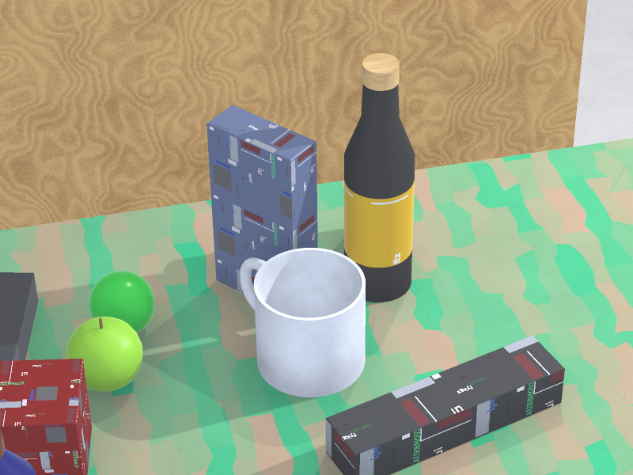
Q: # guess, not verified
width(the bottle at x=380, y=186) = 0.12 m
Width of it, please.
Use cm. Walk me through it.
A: Distance from the camera ~ 146.8 cm
Edges: (344, 177), (414, 177)
Span in the image = 414 - 344 = 70 px
Focal length ~ 1740 px
Actual span = distance from the camera * span in the image / focal length = 146.8 * 70 / 1740 = 5.9 cm
